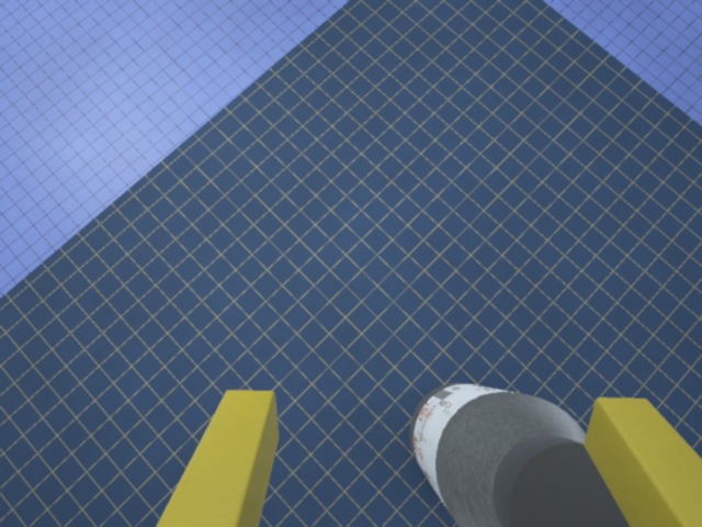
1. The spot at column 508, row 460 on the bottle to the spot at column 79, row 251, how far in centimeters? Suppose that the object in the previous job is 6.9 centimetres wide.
approximately 21.9 centimetres
